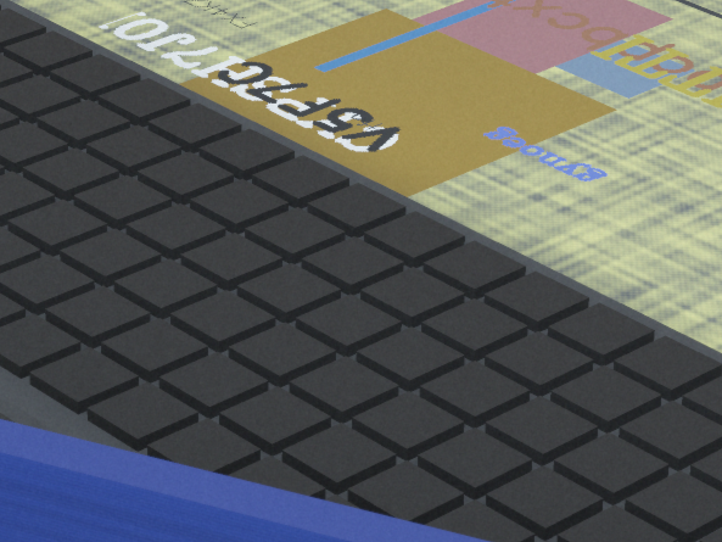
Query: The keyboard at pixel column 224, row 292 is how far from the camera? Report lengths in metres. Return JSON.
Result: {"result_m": 0.666}
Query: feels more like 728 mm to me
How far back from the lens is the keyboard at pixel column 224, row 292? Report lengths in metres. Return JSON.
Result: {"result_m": 0.666}
